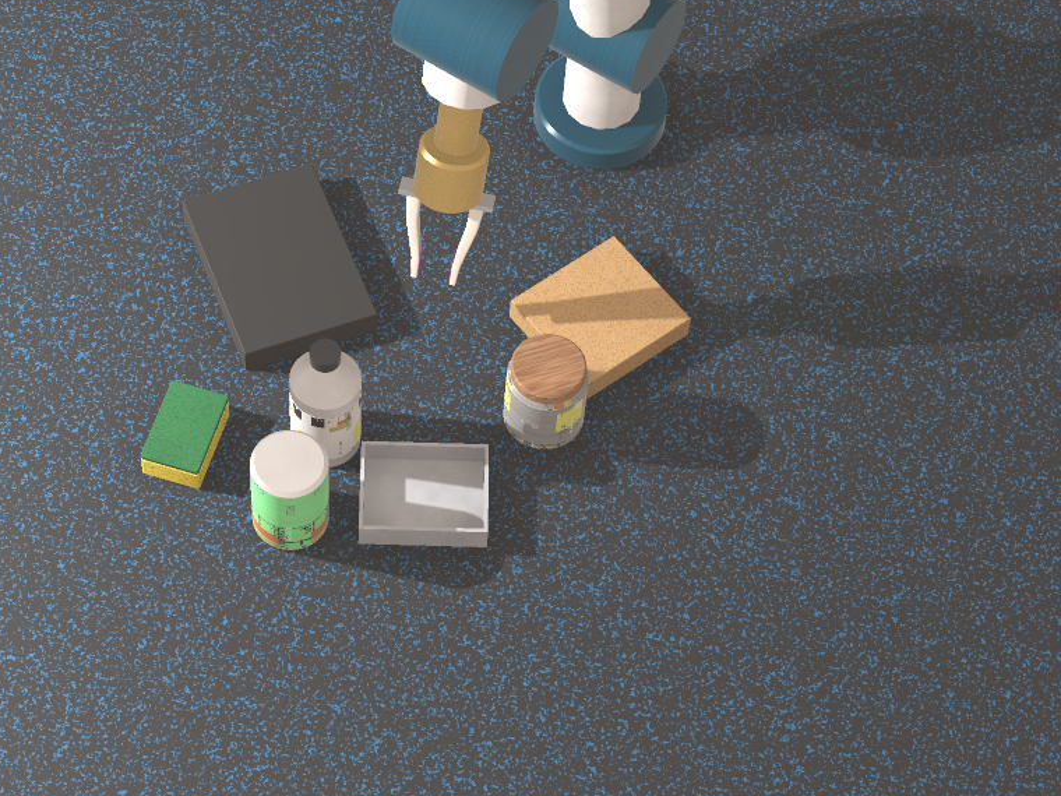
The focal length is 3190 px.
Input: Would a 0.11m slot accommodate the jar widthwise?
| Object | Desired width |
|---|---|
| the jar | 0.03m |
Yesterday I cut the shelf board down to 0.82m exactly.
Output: Yep.
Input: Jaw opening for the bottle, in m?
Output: 0.07m.
